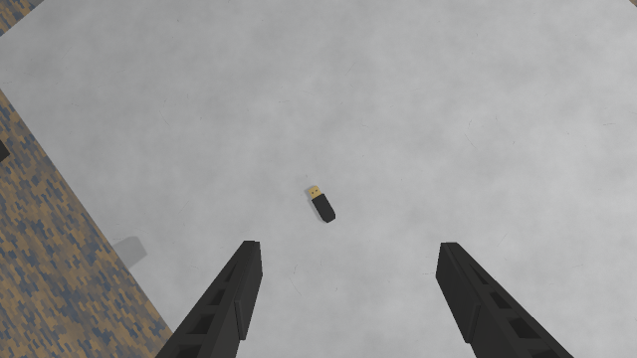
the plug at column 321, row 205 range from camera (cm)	38.2
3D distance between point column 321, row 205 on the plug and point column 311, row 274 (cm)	8.2
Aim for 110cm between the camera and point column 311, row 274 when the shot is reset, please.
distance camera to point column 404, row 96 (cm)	39.4
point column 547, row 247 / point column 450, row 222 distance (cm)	10.7
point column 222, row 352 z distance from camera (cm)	9.6
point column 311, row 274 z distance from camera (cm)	38.4
